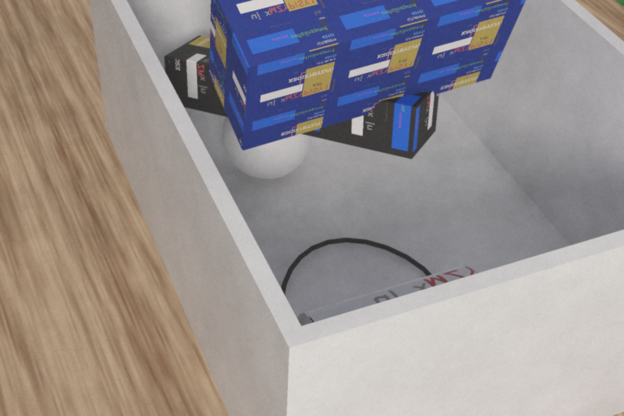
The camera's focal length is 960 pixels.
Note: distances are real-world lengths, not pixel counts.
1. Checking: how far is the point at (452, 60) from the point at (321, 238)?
6.8 inches
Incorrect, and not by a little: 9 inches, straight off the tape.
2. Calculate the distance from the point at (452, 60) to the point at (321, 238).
9 inches
